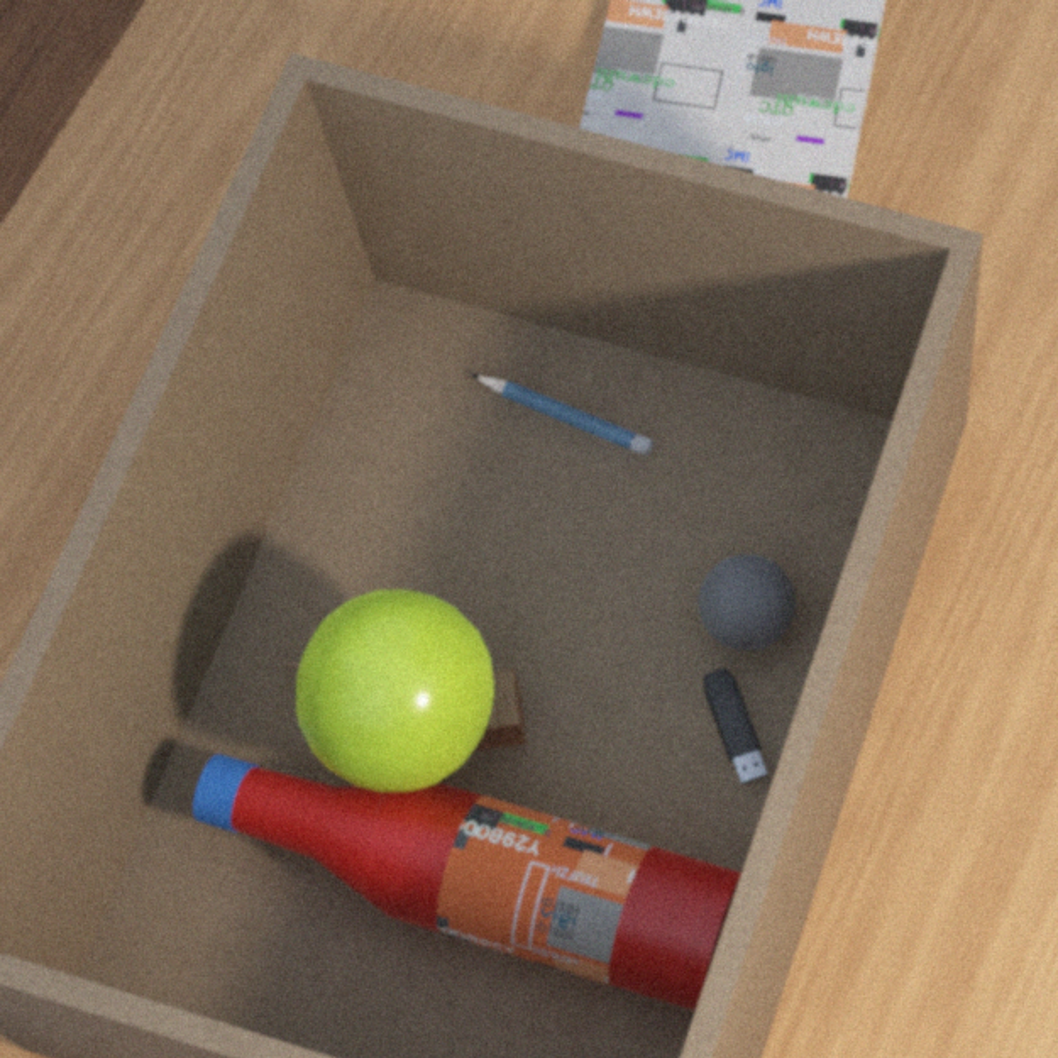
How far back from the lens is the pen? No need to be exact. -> 119 cm.
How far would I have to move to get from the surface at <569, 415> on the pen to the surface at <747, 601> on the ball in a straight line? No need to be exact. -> 14 cm.
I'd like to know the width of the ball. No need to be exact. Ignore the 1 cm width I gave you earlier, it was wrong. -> 4 cm.
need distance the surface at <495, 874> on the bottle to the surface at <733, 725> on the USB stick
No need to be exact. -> 14 cm.
